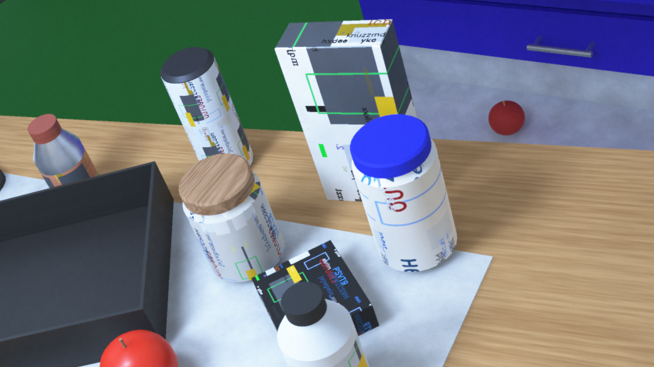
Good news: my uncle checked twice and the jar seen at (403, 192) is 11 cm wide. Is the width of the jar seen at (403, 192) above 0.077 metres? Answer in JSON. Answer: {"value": true}
